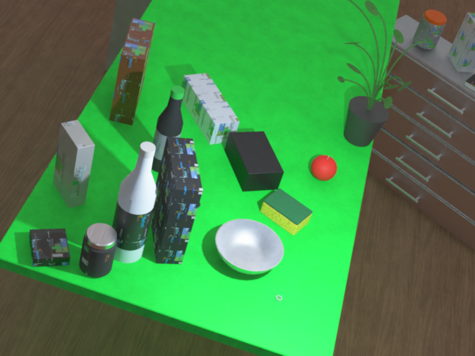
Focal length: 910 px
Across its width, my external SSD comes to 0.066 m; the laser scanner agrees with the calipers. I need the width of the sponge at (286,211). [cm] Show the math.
Depth ~ 212.9 cm
Edge pixels: (277, 223), (295, 199)
Apparent span = sqrt((295 - 277)**2 + (223 - 199)**2) = 30 px
True span = depth * apparent span / focal length = 212.9 * 30 / 910 = 7.0 cm
